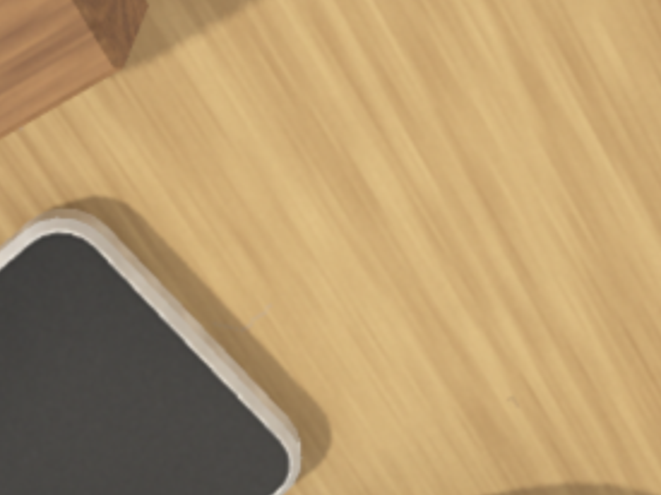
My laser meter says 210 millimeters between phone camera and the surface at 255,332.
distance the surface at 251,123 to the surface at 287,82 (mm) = 8
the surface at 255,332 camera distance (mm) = 210
